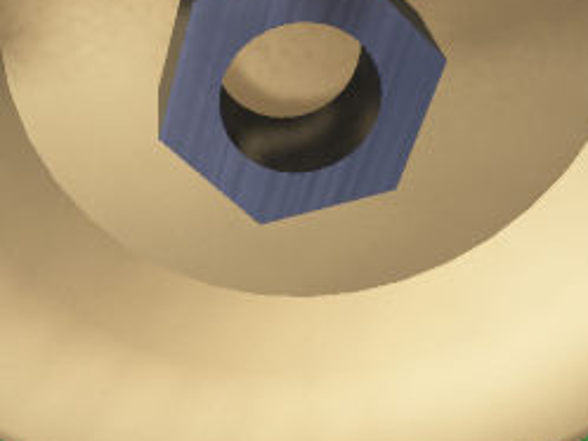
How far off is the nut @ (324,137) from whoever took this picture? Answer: 17.4cm
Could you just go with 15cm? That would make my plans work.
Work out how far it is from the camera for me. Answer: 17.4cm
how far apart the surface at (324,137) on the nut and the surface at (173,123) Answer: 2.7cm
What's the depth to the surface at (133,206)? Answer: 18.9cm
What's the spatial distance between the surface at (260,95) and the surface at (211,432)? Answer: 6.7cm
